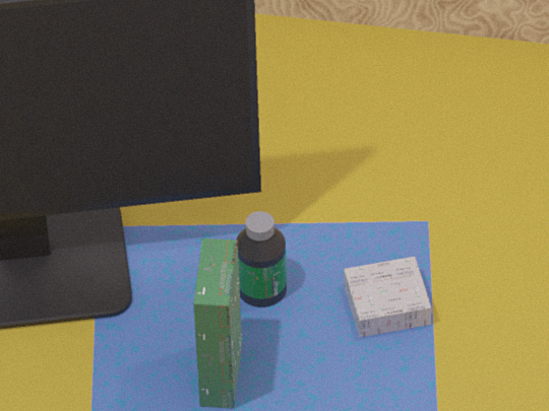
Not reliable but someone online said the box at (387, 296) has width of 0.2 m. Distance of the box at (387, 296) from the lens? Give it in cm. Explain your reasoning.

Actual span ≈ 8.2 cm
Edges: (350, 303), (425, 290)
Span in pixels = √((425 − 350)² + (303 − 290)²) = 76 px
Focal length ≈ 3210 px
Depth = focal length × actual span / span in pixels = 3210 × 8.2 / 76 = 346.3 cm
